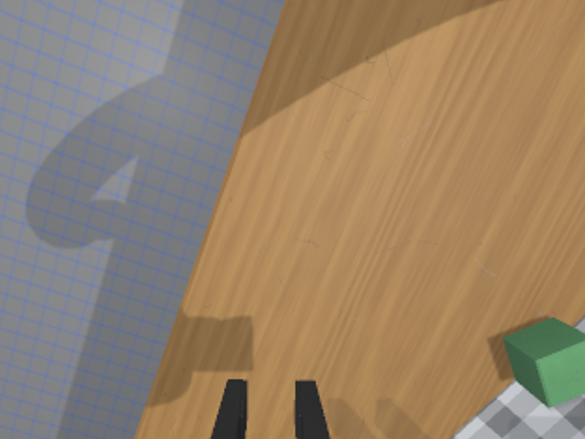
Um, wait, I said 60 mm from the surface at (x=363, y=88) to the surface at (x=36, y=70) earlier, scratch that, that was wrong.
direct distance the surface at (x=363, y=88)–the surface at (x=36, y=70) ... 936 mm
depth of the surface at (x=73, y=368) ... 977 mm
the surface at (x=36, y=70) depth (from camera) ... 887 mm
